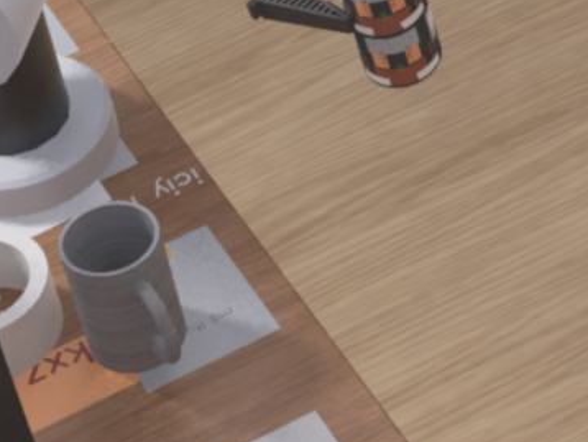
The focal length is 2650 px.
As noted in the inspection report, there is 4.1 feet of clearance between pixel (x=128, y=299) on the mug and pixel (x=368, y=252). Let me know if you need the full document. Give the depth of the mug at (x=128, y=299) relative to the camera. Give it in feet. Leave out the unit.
5.5
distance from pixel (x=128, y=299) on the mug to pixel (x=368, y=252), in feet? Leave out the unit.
4.1
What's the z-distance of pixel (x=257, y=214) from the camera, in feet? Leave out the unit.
9.8
